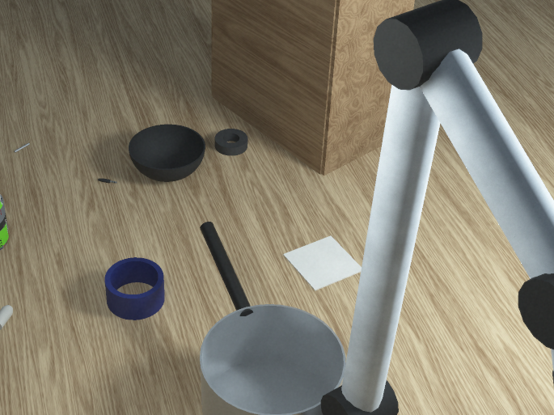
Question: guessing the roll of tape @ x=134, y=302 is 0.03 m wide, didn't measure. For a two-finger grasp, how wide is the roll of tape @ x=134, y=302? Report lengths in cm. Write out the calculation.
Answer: Depth ≈ 152.1 cm
Edge pixels: (105, 290), (164, 287)
Size in pixels = sqrt((164 - 105)^2 + (290 - 287)^2) = 59 px
Focal length ≈ 970 px
Physical size = depth * size in pixels / focal length = 152.1 * 59 / 970 = 9.3 cm
